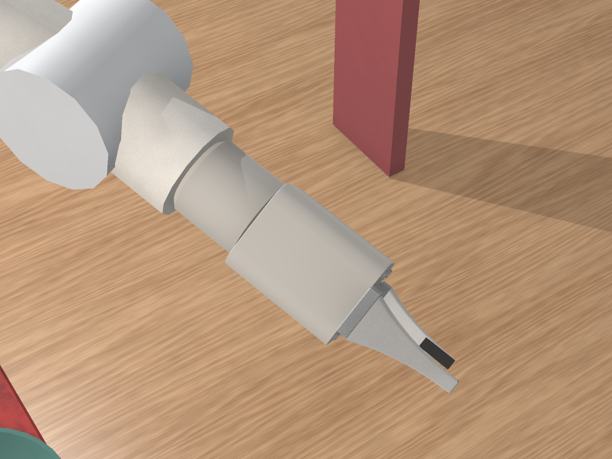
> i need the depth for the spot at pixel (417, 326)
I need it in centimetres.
55.7 cm
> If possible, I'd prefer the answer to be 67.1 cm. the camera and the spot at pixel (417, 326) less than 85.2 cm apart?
yes
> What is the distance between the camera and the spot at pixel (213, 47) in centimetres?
230.6 cm
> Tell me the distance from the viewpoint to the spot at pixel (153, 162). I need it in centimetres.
50.2 cm
